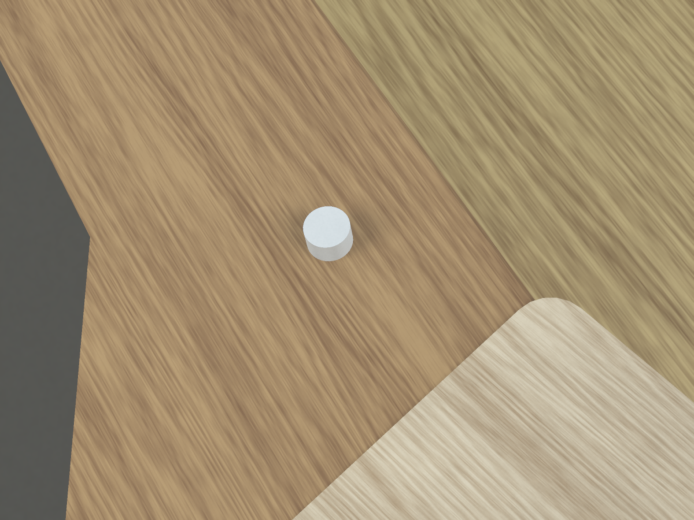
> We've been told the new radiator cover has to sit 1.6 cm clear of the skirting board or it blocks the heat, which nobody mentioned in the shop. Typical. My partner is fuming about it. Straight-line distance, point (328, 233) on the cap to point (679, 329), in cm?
90.9 cm
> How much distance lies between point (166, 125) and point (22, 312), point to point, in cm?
26.8 cm
